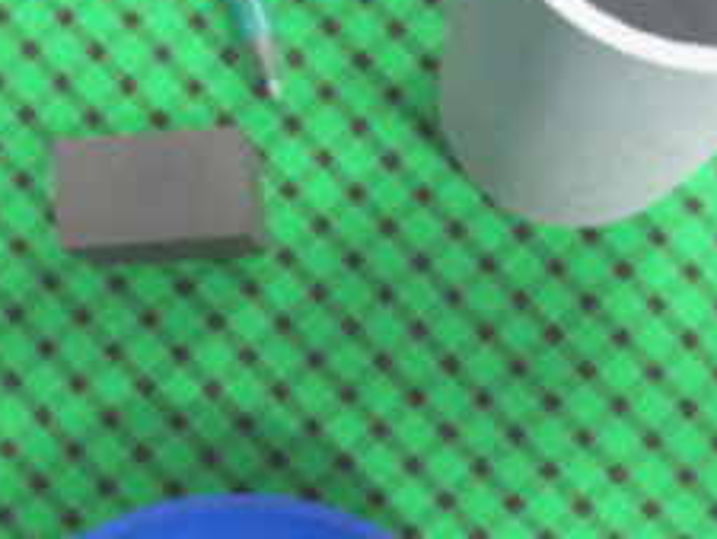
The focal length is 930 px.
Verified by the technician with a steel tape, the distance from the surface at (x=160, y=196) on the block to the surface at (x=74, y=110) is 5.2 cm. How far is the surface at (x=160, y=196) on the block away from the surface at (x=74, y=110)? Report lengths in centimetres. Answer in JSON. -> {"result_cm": 5.2}
